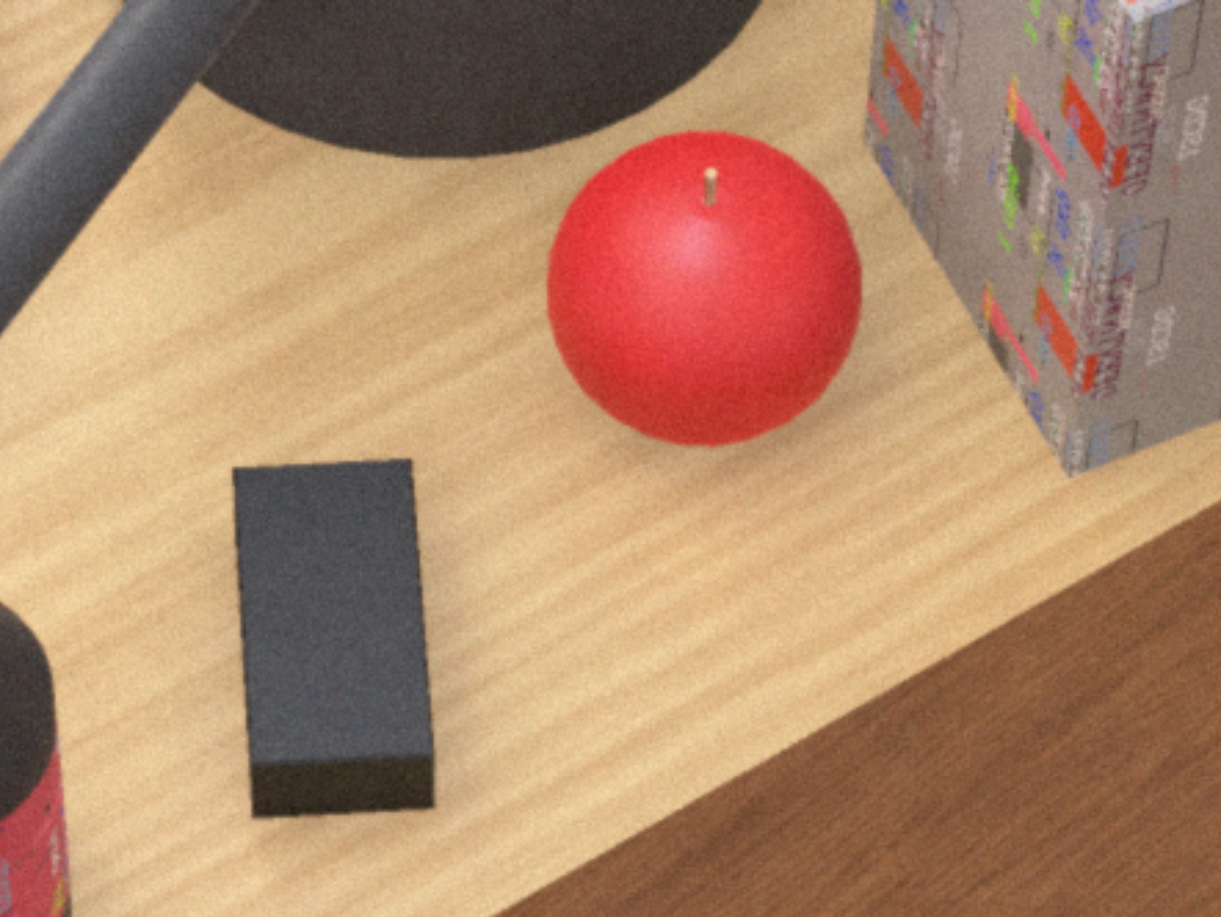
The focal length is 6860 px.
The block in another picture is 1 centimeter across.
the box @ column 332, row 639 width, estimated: 4 centimeters
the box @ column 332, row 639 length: 8 centimeters
